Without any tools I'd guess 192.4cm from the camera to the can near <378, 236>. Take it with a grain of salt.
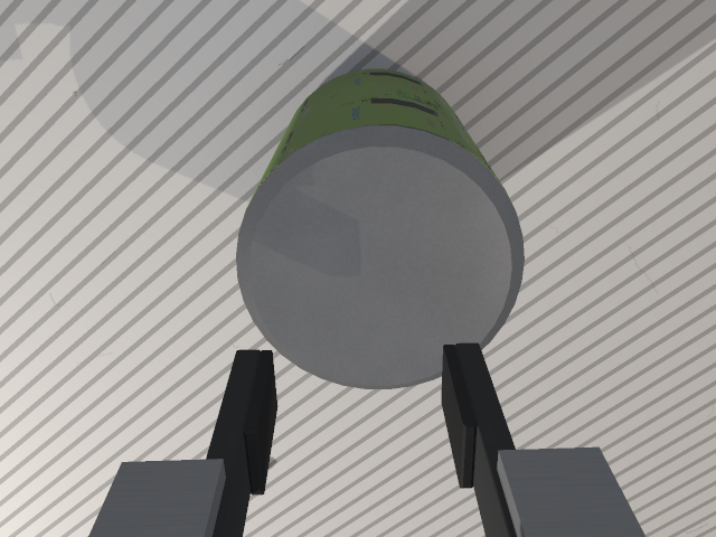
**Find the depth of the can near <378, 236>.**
16.1cm

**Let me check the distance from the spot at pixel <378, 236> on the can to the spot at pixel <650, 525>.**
27.5cm

